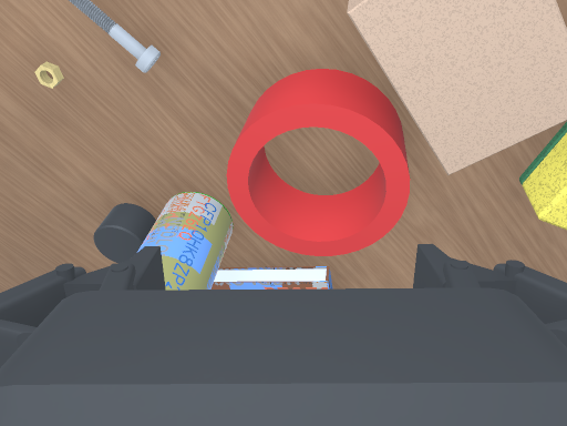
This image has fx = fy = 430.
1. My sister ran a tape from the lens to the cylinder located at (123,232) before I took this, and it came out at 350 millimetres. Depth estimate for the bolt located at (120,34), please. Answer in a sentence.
The bolt located at (120,34) has a depth from the camera of 269 millimetres.
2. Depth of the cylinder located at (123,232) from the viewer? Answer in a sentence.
The z-distance from the camera to the cylinder located at (123,232) is 350 millimetres.
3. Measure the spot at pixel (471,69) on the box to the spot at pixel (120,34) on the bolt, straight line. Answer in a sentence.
A string stretched from the spot at pixel (471,69) on the box to the spot at pixel (120,34) on the bolt would measure 209 millimetres.
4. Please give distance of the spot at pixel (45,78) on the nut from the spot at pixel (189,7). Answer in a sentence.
The direct distance between the spot at pixel (45,78) on the nut and the spot at pixel (189,7) works out to 124 millimetres.
